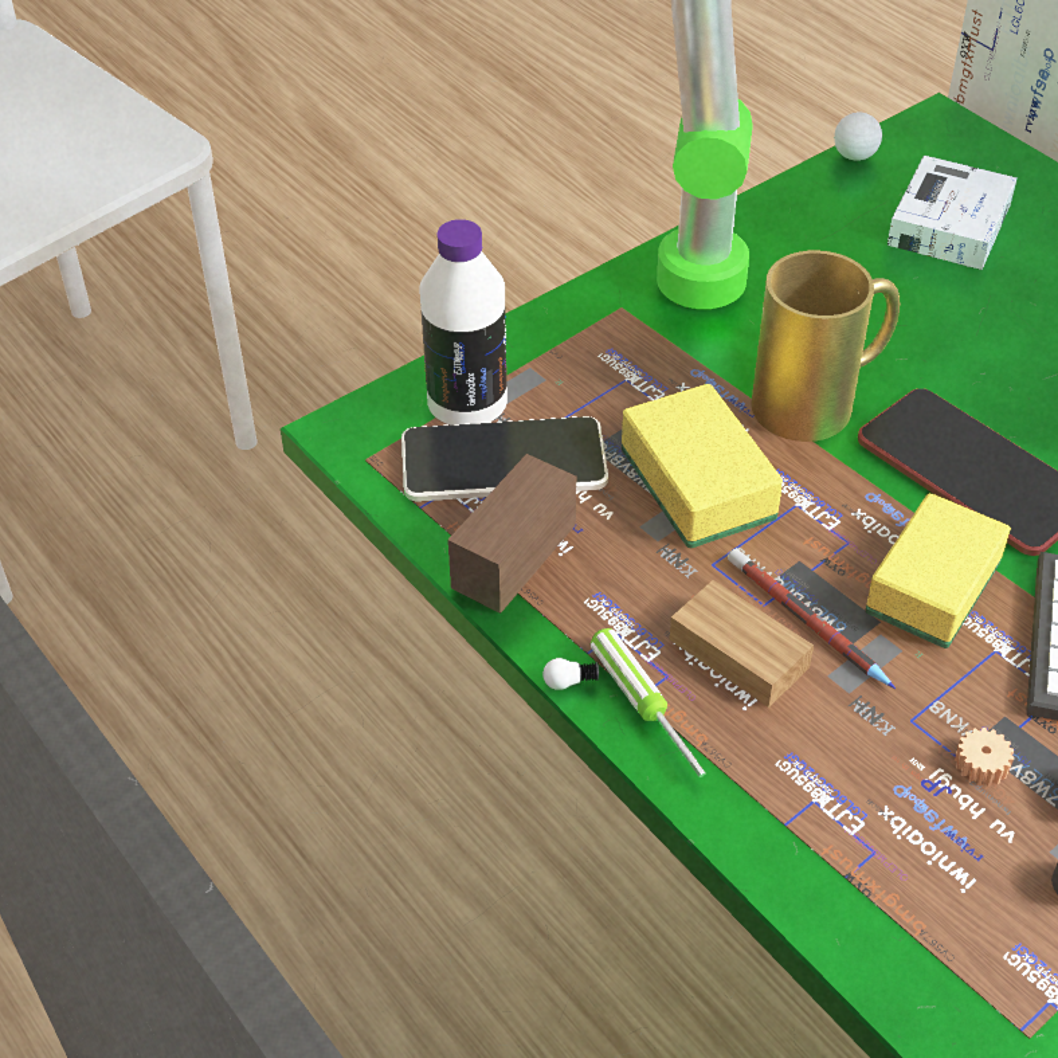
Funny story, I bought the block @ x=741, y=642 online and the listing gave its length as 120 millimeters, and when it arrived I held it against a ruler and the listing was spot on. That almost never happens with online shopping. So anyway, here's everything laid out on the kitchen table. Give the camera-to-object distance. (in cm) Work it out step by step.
Actual span ≈ 12.0 cm (from the question)
Edges: (685, 606), (797, 680)
Apparent span = √((797 − 685)² + (680 − 606)²) = 134 px
Focal length ≈ 1680 px
Distance = focal length × actual span / apparent span = 1680 × 12.0 / 134 = 150.4 cm
